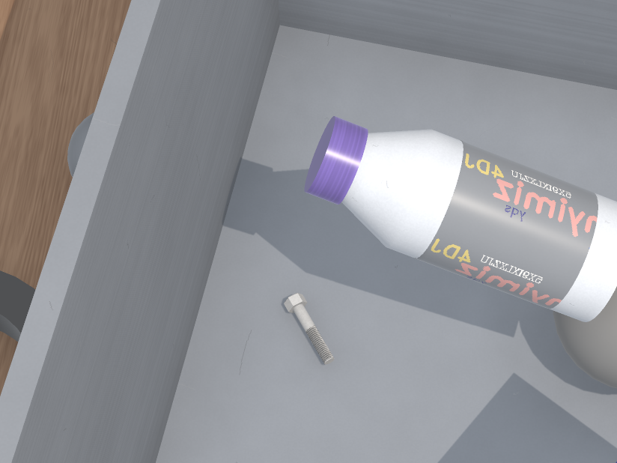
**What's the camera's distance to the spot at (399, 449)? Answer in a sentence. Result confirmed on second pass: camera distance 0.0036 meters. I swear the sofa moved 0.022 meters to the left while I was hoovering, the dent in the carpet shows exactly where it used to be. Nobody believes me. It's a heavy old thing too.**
I think there's been a mix-up: it looks like 0.697 meters, not 0.0036 meters.

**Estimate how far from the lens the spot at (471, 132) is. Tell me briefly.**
0.762 meters, roughly.

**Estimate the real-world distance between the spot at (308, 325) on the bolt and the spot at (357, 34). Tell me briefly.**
Looks like 0.146 meters.

